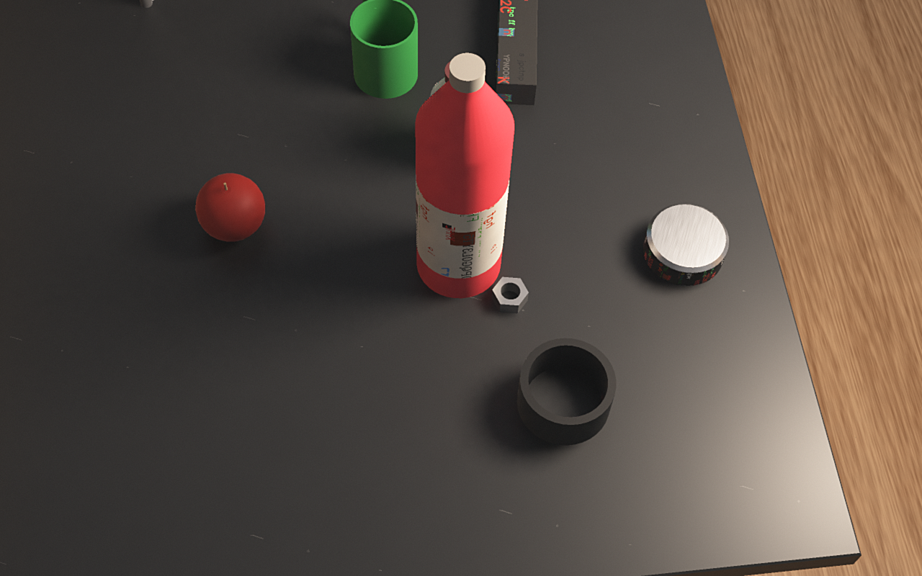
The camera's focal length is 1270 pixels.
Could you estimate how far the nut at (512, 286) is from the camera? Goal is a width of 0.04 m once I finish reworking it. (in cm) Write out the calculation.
True size ≈ 3.6 cm
Edges: (492, 295), (527, 295)
Apparent size = 527 − 492 = 35 px
Distance = focal length × true size ÷ apparent size = 1270 × 3.6 ÷ 35 = 130.6 cm
